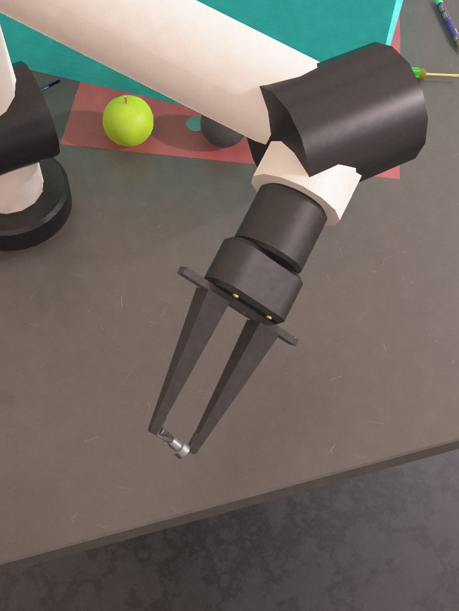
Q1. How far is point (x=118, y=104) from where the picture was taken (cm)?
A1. 92.2 cm

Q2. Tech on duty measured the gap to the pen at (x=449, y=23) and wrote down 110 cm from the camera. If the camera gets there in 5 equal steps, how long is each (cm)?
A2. 22 cm

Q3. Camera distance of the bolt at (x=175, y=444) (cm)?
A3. 58.4 cm

